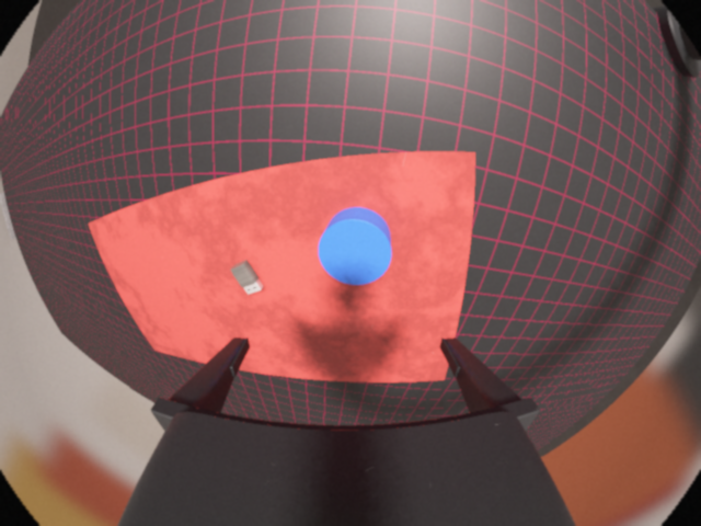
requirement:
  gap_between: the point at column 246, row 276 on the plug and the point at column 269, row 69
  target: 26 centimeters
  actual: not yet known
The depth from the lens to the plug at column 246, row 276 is 21 centimeters.
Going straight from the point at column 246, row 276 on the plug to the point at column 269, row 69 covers 17 centimeters.
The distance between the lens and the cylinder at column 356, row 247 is 17 centimeters.
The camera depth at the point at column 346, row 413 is 34 centimeters.
